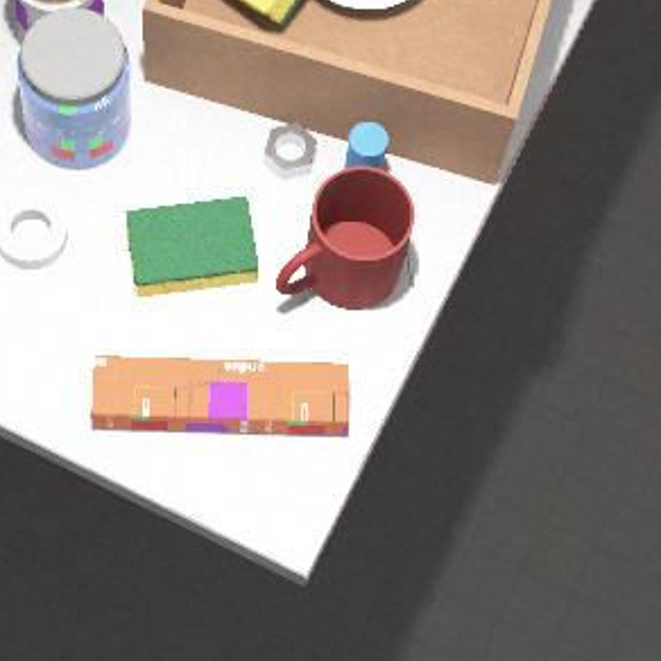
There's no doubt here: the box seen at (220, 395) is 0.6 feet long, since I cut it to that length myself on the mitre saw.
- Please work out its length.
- 0.6 feet
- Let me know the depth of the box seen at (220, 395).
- 4.9 feet
